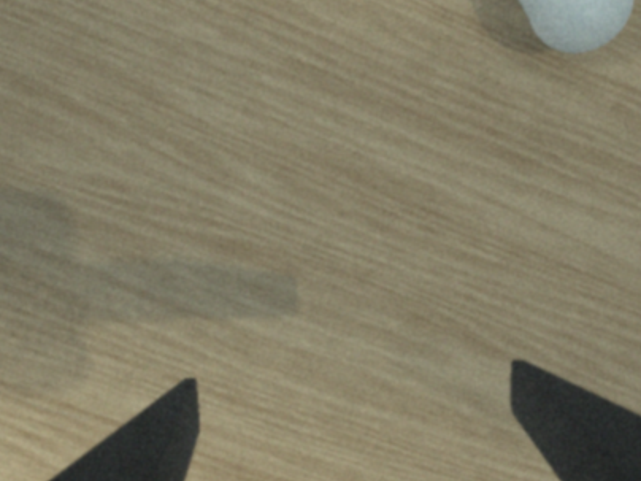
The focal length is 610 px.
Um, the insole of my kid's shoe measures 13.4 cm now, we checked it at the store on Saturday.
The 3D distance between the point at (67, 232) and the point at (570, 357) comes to 16.5 cm.
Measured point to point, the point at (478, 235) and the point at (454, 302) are 2.3 cm apart.
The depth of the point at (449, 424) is 20.2 cm.
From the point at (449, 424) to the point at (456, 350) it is 2.5 cm.
